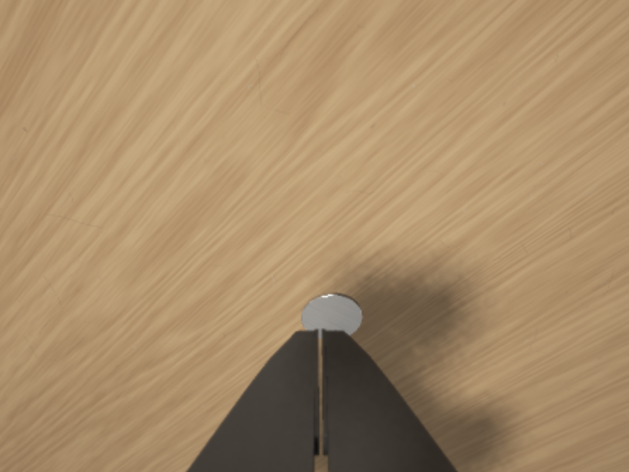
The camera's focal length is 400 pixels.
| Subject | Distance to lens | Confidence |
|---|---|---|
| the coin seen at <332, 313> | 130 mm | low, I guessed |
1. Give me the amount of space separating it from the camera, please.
around 159 mm
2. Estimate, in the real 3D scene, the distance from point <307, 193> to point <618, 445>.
around 224 mm
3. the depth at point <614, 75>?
around 111 mm
